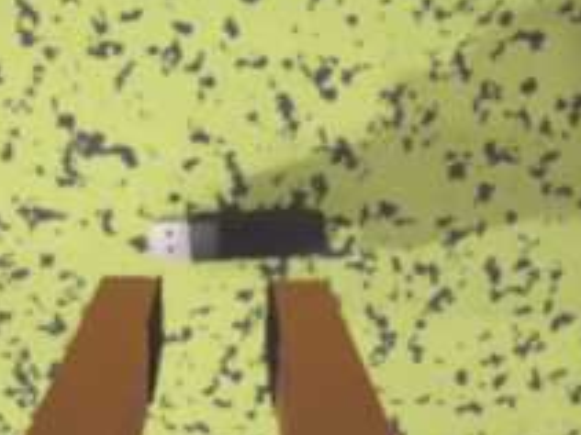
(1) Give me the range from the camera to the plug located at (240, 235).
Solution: 16.3 centimeters.
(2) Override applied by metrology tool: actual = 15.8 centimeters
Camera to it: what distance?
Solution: 15.8 centimeters.
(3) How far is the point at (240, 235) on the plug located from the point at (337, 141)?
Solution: 4 centimeters.
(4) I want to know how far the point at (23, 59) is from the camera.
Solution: 14 centimeters.
